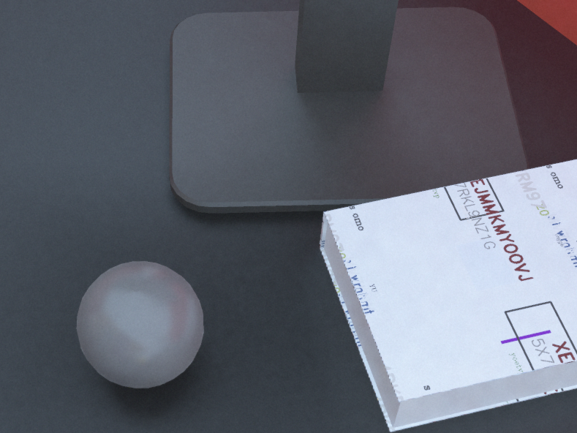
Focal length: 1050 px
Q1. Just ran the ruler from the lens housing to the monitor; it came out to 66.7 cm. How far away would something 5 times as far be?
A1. 333.5 cm

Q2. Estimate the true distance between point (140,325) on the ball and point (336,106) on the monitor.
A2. 23.2 cm

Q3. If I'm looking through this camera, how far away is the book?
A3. 55.7 cm

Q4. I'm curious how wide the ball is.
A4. 6.4 cm

